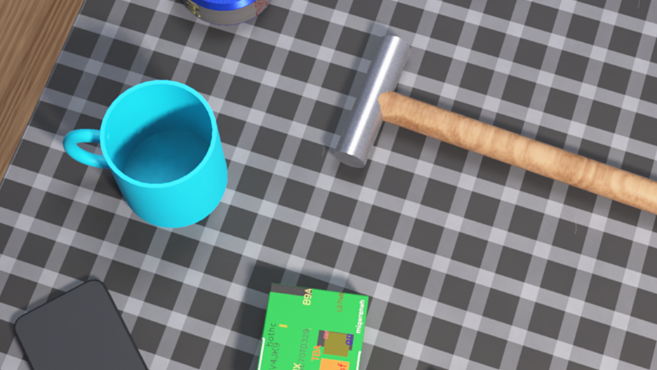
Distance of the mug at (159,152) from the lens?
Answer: Somewhere near 1.02 m.
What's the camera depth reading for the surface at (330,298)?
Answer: About 0.949 m.
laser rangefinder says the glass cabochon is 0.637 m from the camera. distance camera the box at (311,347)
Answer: Roughly 0.937 m from the viewpoint.
